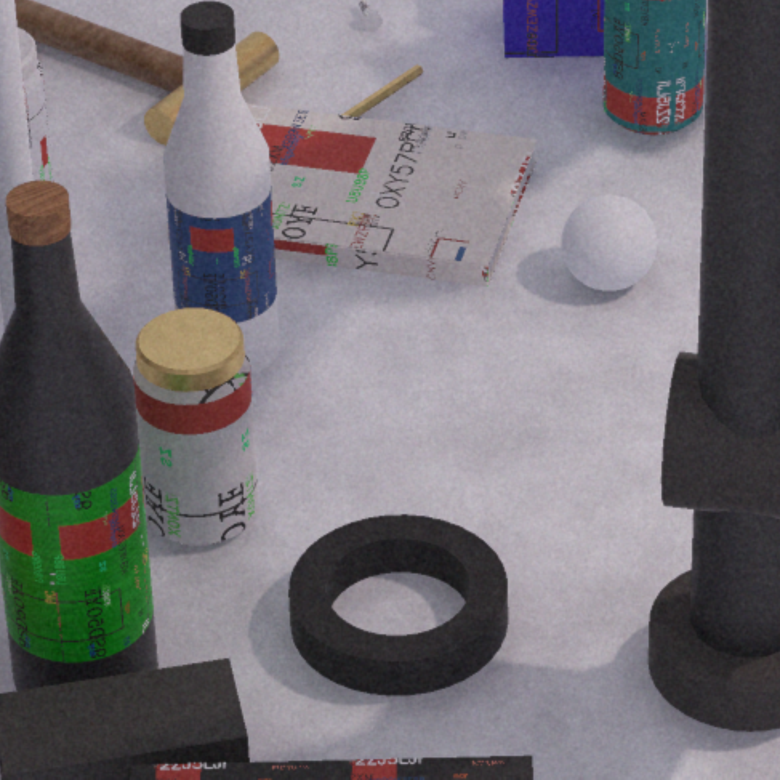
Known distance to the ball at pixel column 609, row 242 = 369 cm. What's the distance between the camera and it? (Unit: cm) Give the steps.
Distance = 369.0 cm (given)
So the depth is 369.0 cm.
